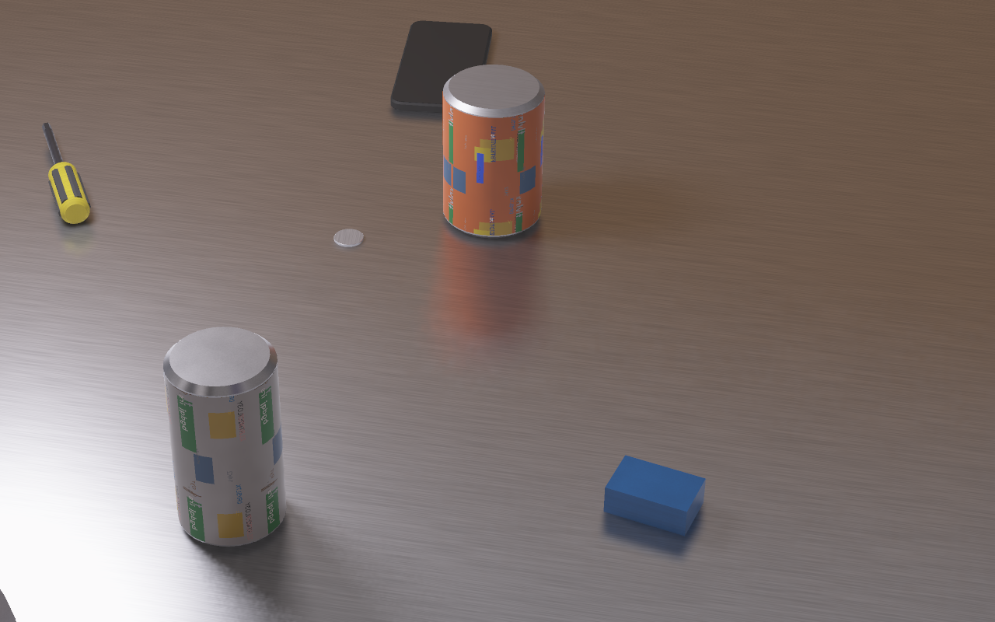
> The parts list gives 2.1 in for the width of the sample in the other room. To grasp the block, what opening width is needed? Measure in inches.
1.5 in
